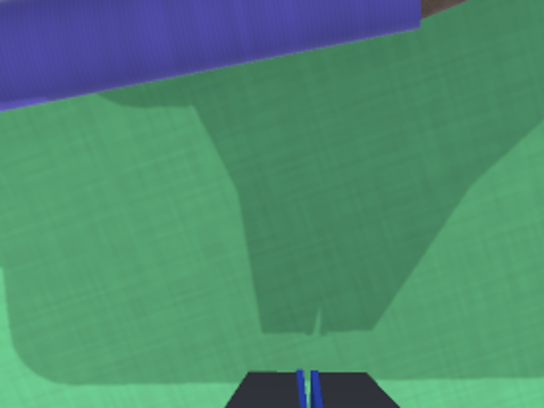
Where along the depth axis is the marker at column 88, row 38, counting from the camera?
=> 131 mm.
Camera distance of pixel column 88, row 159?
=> 152 mm.
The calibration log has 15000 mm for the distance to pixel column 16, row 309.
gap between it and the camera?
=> I think there's been a mix-up: it looks like 160 mm, not 15000 mm.
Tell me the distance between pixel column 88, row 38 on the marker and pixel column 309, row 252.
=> 50 mm.
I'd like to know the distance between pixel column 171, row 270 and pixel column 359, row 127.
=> 36 mm.
